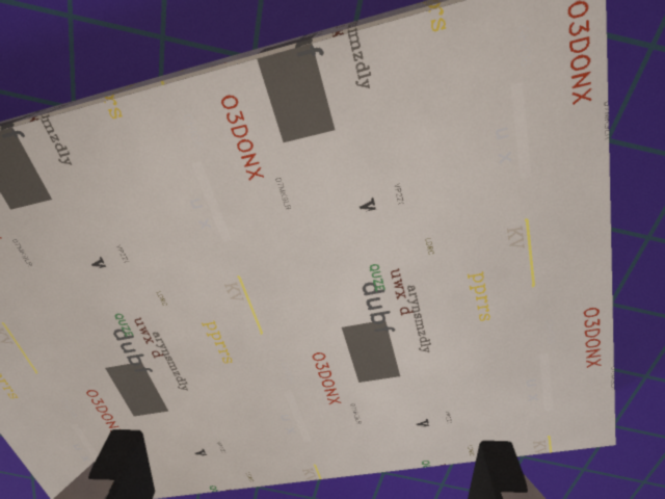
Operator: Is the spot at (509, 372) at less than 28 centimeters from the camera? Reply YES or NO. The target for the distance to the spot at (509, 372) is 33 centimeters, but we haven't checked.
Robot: YES
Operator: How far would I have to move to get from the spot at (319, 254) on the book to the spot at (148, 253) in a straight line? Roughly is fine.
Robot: 6 centimeters
